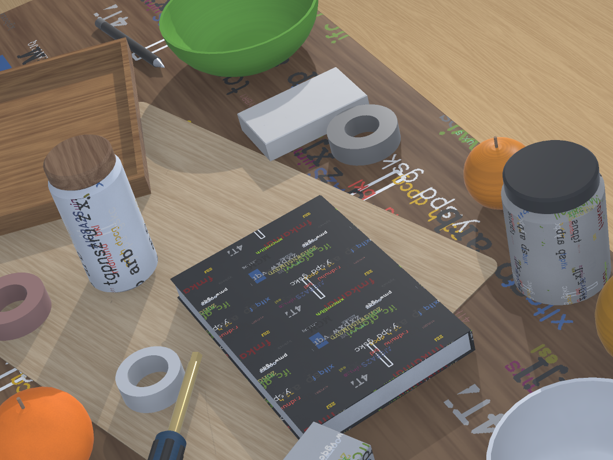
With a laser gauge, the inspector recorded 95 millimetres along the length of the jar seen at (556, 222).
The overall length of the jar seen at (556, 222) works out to 95 millimetres.
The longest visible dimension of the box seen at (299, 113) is 85 millimetres.
